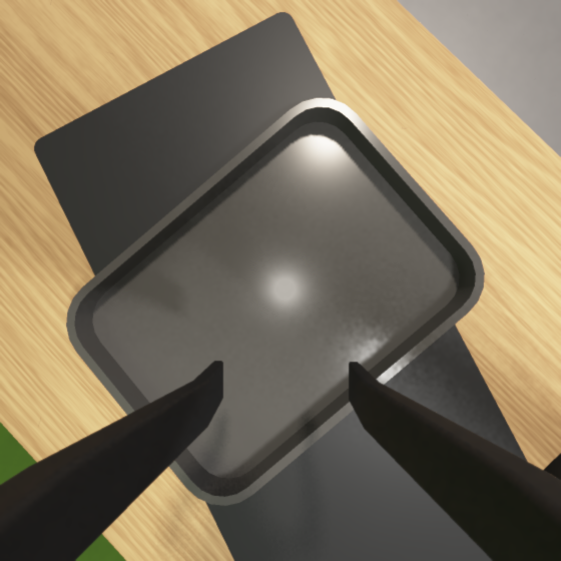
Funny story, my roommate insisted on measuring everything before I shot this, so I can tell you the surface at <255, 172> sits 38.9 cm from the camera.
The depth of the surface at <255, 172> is 38.9 cm.
